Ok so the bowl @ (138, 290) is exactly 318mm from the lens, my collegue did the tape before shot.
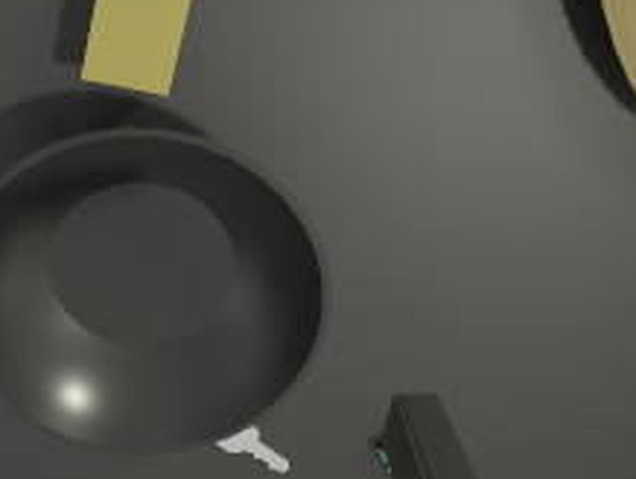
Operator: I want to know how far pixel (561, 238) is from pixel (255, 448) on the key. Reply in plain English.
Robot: It comes to 209mm.
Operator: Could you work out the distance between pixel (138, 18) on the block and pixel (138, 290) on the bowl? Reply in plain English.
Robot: I get 134mm.
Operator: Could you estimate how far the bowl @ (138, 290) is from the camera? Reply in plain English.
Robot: Based on your figure, 318mm.
